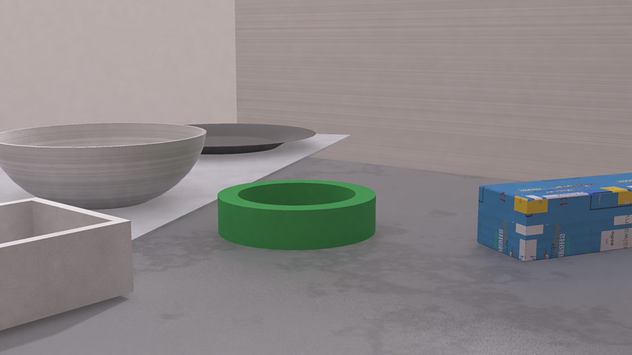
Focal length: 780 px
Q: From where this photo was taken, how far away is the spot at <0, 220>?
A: 0.404 meters.
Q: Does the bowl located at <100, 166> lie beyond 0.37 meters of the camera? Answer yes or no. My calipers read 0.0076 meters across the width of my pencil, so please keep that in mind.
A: yes
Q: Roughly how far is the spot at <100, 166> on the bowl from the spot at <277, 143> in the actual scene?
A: Close to 0.349 meters.
